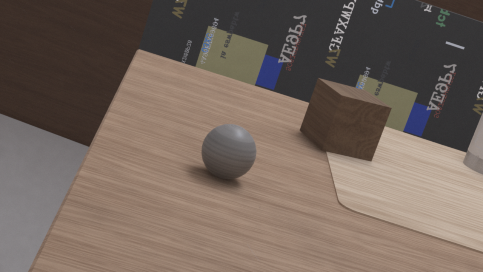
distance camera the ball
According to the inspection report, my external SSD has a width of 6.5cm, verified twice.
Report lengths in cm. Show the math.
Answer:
Physical size ≈ 3.9 cm
Edges: (201, 151), (256, 151)
Apparent size = 256 - 201 = 55 px
Focal length ≈ 900 px
Depth = focal length × physical size / apparent size = 900 × 3.9 / 55 = 63.8 cm
